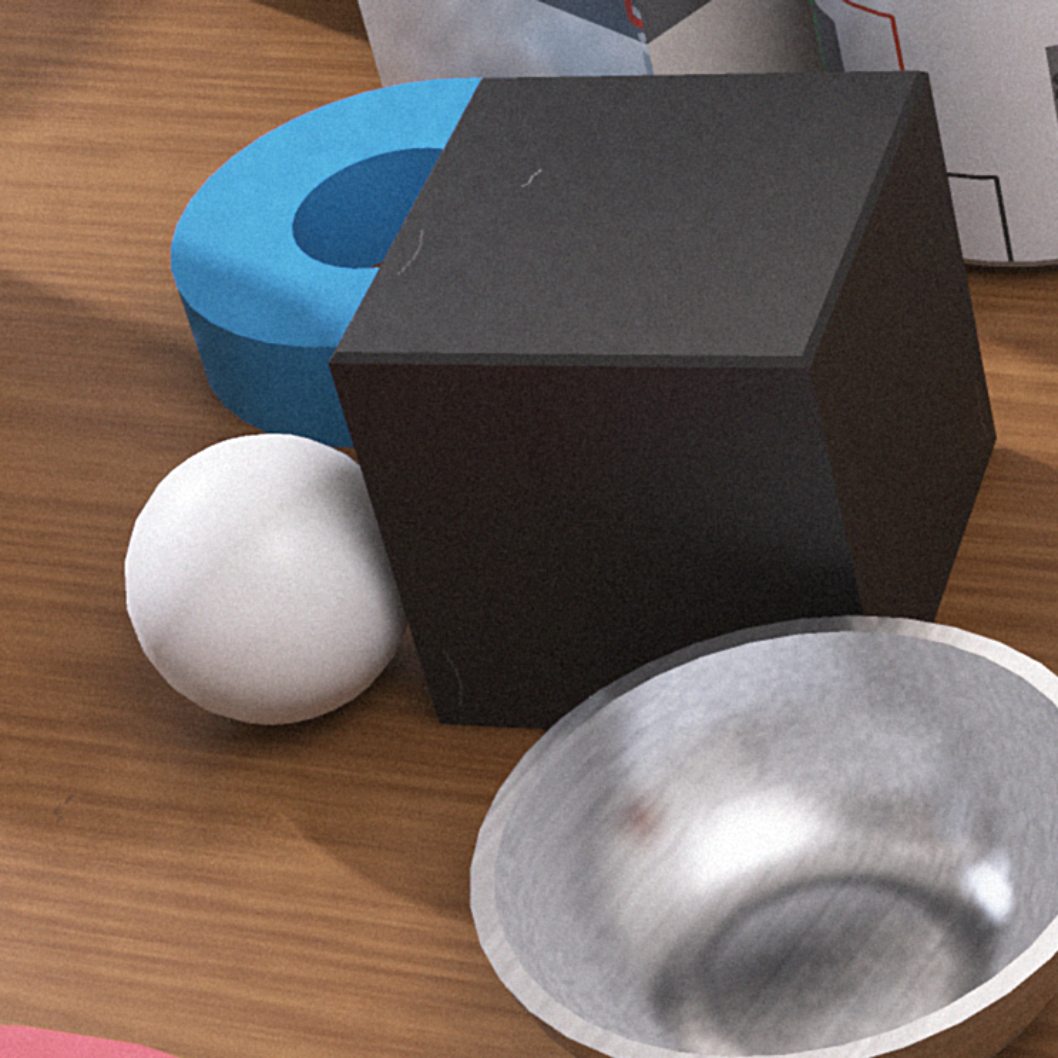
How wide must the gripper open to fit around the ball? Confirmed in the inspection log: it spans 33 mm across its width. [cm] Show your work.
Physical span = 3.3 cm (your figure)
So the width is 3.3 cm.
